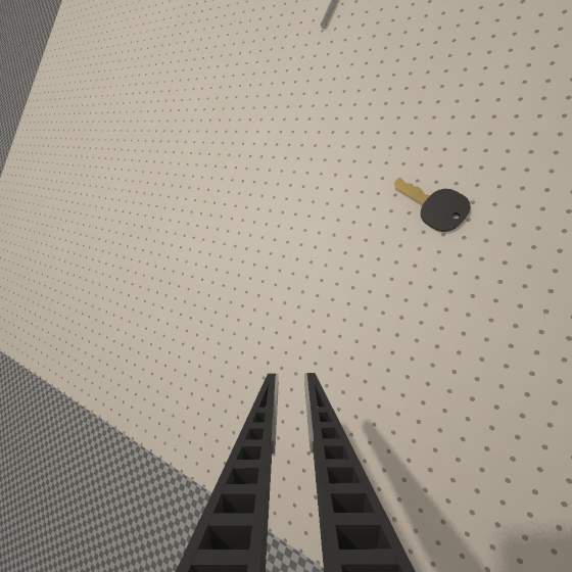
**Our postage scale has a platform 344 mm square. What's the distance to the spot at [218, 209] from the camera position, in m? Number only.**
0.24

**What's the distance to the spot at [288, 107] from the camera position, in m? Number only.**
0.23

